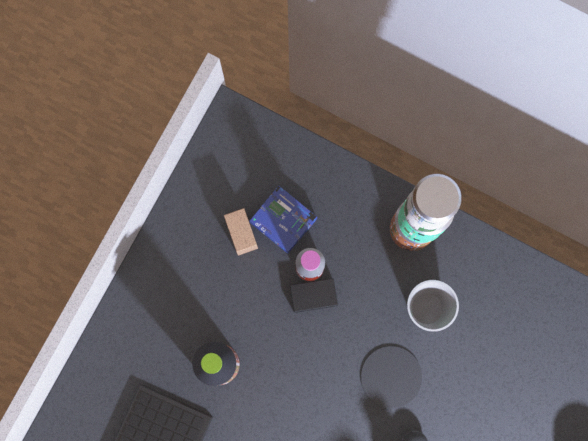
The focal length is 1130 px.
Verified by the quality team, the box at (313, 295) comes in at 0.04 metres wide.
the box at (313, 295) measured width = 0.04 metres
